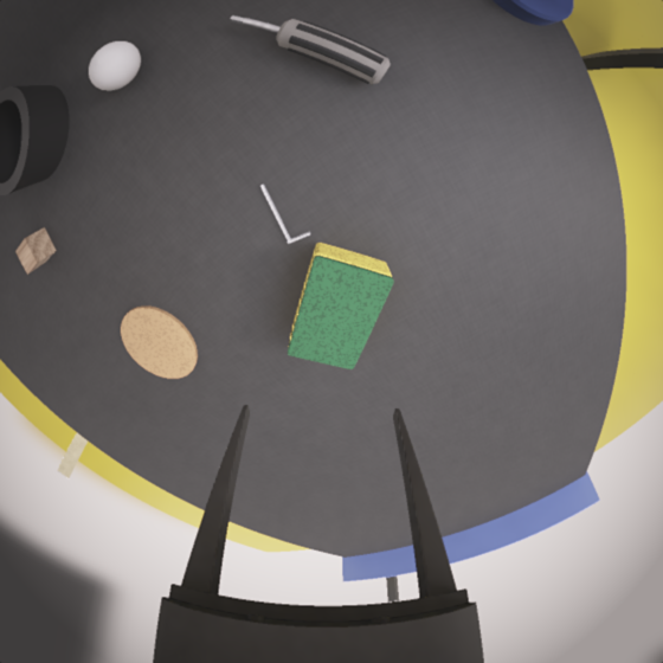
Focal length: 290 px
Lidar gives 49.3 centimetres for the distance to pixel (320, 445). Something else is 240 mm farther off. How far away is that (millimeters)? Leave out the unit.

733

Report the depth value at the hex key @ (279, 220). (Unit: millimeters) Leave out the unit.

265

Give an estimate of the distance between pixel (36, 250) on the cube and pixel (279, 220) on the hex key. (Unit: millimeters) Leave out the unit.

341

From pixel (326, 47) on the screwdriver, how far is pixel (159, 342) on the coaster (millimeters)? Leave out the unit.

387

